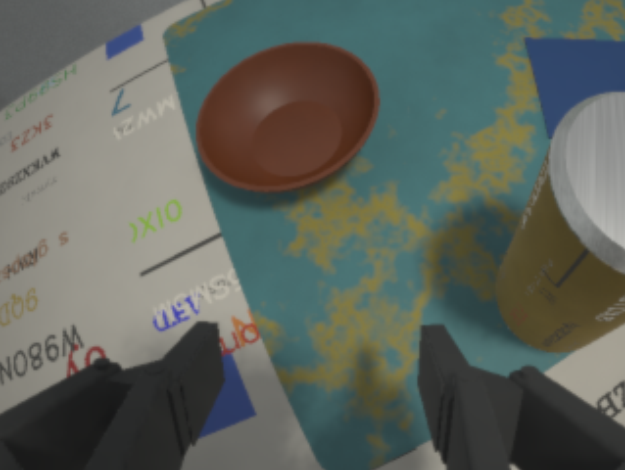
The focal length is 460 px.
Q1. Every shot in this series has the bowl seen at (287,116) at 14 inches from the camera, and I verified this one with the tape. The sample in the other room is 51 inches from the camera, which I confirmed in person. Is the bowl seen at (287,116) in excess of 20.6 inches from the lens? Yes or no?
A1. No

